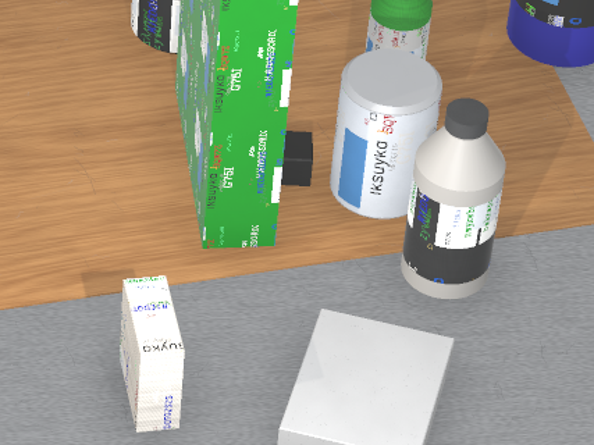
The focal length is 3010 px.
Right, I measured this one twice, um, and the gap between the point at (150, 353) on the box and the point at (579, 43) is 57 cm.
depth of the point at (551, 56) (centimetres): 255
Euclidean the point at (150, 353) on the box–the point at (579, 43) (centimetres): 57
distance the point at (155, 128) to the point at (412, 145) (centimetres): 24
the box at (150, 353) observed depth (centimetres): 215
